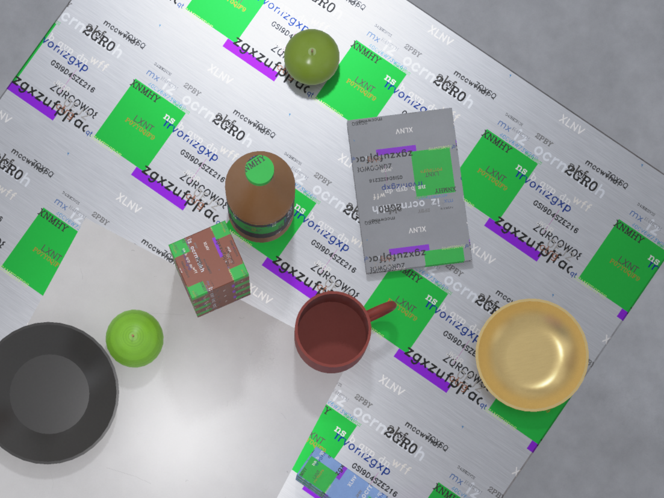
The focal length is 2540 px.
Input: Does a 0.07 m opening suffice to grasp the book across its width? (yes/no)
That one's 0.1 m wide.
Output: no
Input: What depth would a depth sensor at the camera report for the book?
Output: ~2.39 m
